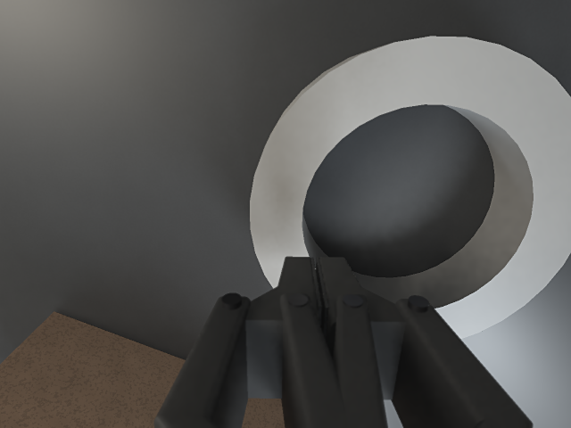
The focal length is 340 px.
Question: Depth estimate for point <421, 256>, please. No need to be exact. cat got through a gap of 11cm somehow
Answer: roughly 15cm

